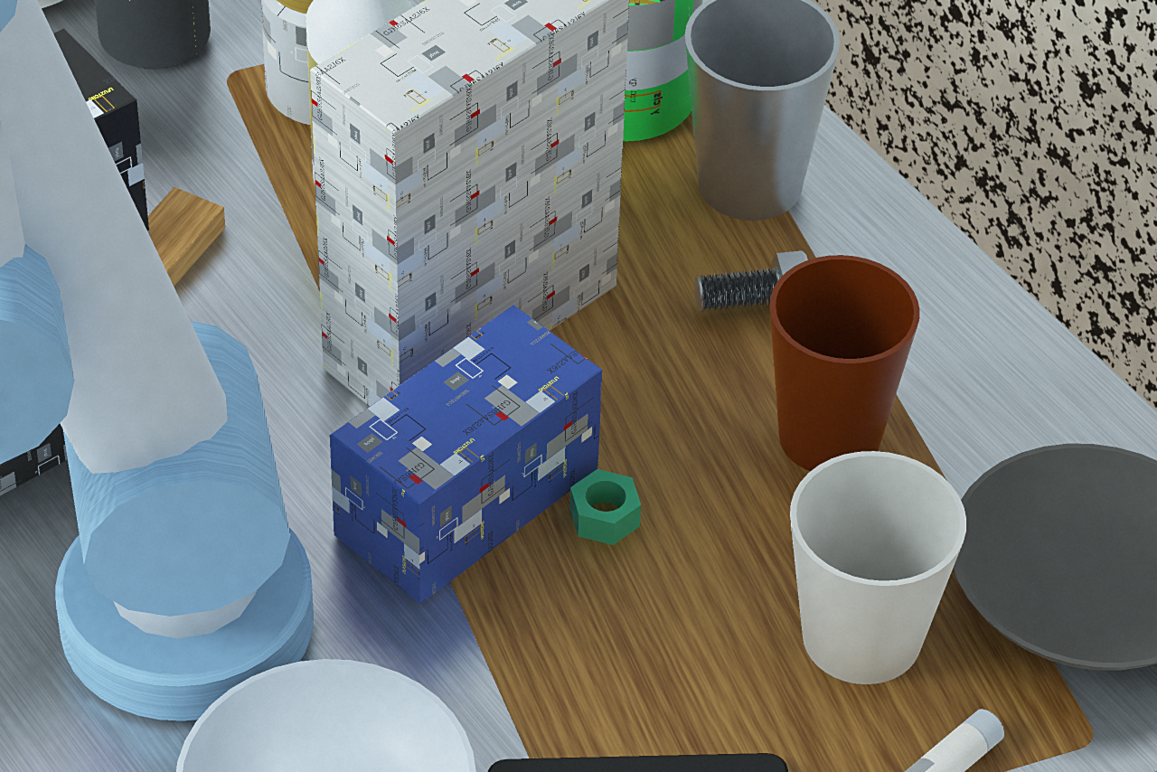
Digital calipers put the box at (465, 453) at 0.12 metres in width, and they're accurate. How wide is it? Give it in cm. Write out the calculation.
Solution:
Real span = 12.0 cm (as stated)
No estimate is needed, so the answer is 12.0 cm.
